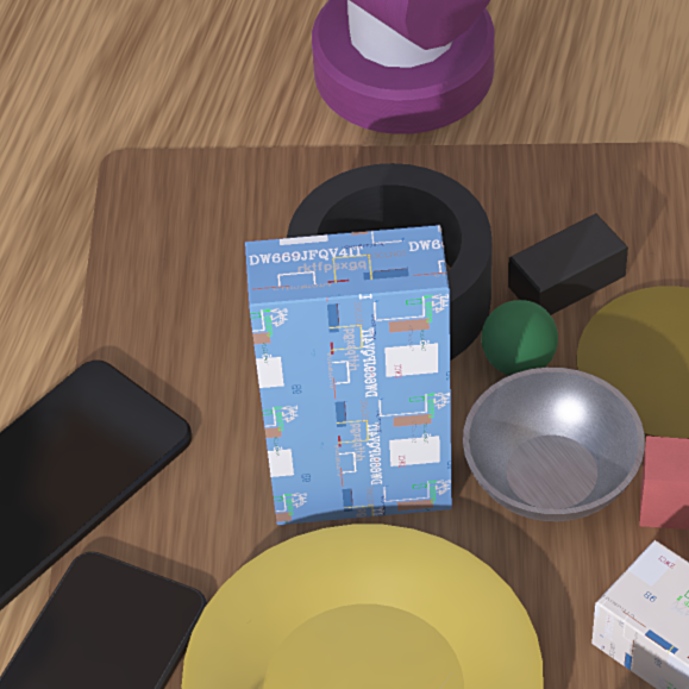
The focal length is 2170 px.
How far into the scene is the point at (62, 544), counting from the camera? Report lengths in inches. Around 42.2 in.
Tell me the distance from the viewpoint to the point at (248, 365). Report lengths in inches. Around 45.2 in.
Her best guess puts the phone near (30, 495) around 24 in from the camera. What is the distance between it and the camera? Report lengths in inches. Around 43 in.
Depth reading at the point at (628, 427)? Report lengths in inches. Around 42.5 in.
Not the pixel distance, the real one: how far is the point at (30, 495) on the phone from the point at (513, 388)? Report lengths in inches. Around 9.8 in.
